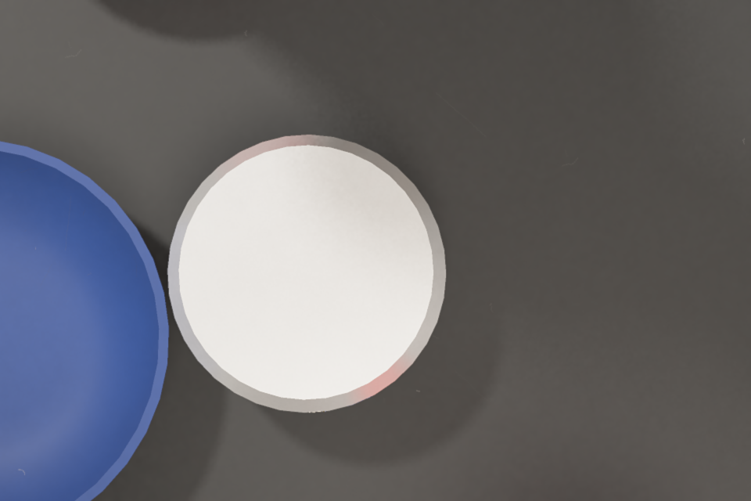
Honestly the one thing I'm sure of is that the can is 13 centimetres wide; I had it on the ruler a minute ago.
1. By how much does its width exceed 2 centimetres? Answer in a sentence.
That would be 11 centimetres.
